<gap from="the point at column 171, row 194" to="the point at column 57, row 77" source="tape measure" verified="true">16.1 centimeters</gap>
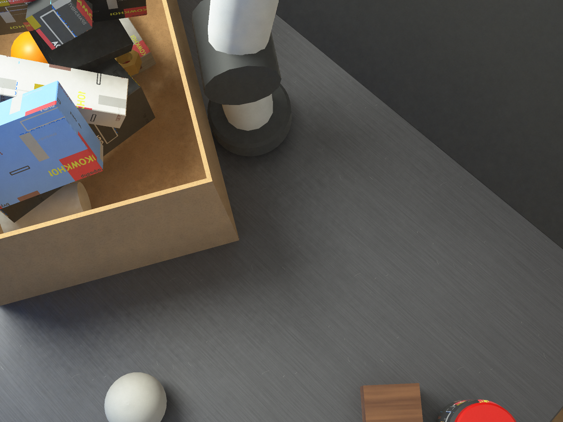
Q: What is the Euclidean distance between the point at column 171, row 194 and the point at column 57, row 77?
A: 16.1 centimeters
